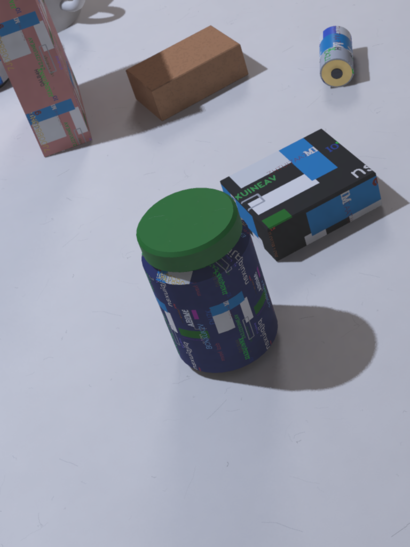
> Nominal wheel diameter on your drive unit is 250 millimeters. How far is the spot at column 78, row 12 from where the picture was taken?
Approximately 1052 millimeters
